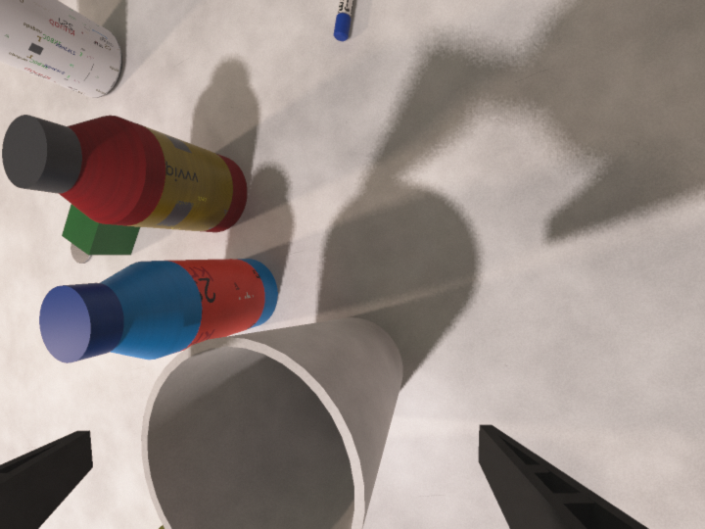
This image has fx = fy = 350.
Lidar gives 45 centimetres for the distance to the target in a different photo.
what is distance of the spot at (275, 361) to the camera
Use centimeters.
about 18.6 centimetres
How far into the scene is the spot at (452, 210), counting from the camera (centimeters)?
about 19.4 centimetres
